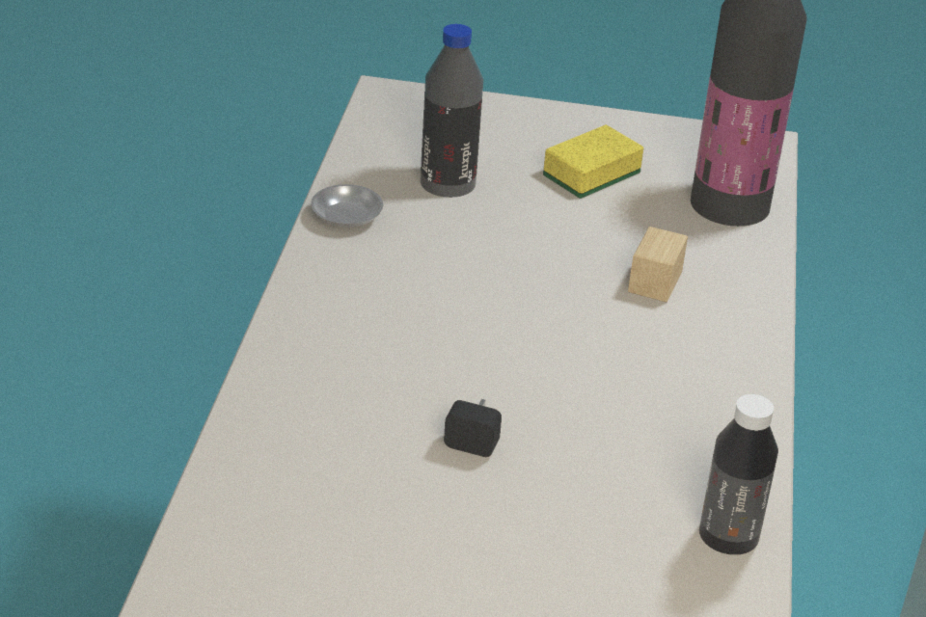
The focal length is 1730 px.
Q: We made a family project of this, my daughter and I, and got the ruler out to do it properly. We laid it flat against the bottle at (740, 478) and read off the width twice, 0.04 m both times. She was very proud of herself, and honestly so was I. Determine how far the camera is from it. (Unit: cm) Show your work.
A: Actual size = 4.0 cm (given)
Edges: (710, 467), (772, 480)
Size in pixels = √((772 − 710)² + (480 − 467)²) = 63 px
Depth = focal length × actual size / size in pixels = 1730 × 4.0 / 63 = 109.8 cm
